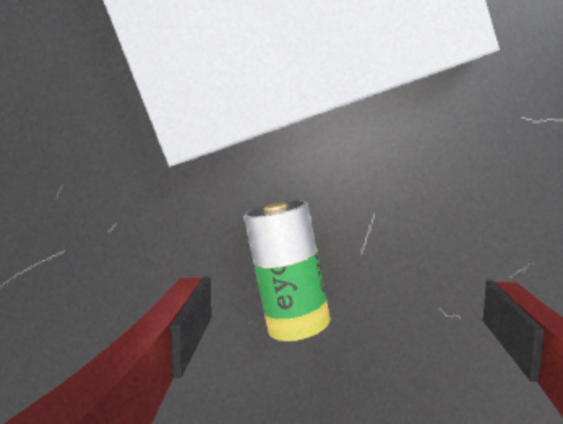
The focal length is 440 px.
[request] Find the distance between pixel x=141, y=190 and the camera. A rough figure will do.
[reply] ~20 centimeters.
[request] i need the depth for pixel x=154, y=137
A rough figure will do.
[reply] ~19 centimeters.
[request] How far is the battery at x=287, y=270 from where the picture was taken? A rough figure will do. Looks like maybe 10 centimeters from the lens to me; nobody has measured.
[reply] ~17 centimeters.
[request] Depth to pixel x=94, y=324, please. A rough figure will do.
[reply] ~21 centimeters.
